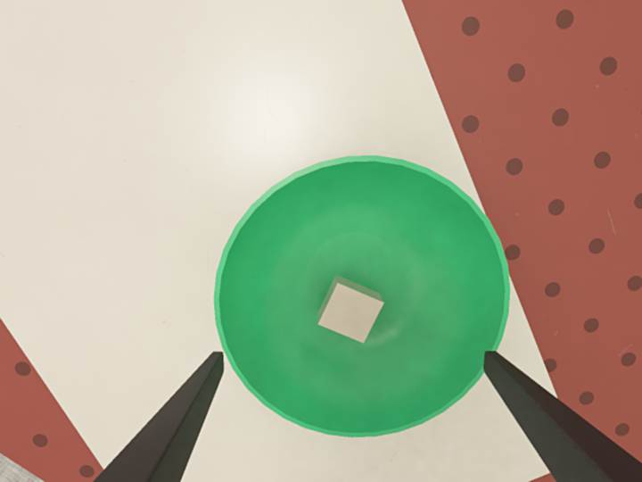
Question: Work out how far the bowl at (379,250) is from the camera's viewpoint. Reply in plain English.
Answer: The camera sees the bowl at (379,250) at a depth of 0.264 m.

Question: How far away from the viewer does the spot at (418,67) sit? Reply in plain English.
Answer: The z-distance from the camera to the spot at (418,67) is 0.246 m.

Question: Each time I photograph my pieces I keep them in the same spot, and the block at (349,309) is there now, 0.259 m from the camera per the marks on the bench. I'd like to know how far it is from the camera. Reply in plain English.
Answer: The z-distance from the camera to the block at (349,309) is 0.259 m.

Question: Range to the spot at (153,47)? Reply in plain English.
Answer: The distance between the lens and the spot at (153,47) is 0.247 m.

